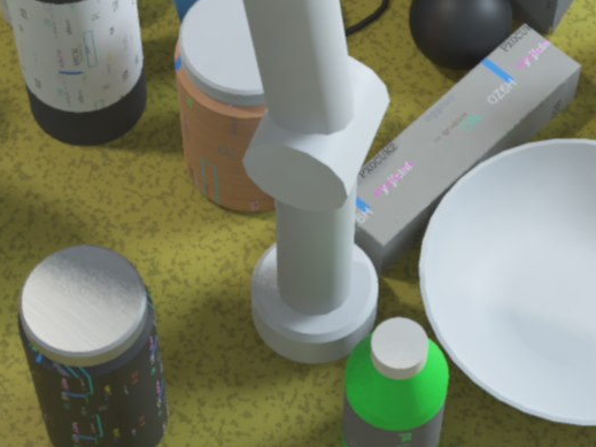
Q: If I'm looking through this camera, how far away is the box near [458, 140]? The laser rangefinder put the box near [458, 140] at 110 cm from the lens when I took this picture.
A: 110 cm
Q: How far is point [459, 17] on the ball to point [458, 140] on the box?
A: 7.6 cm
